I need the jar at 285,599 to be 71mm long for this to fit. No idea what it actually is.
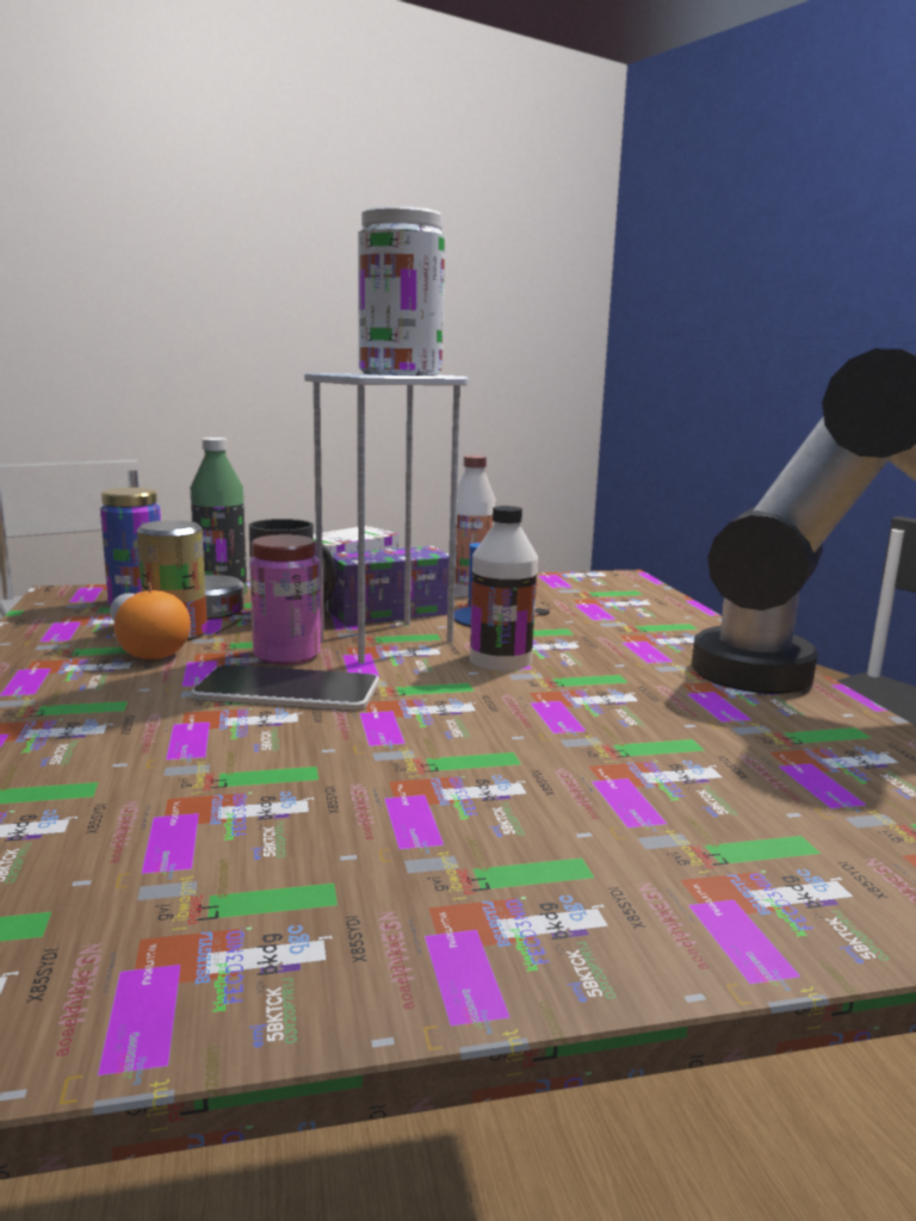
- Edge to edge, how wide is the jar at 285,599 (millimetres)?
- 67mm.
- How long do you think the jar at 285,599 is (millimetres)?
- 128mm.
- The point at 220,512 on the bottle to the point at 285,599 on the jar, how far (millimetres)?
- 278mm.
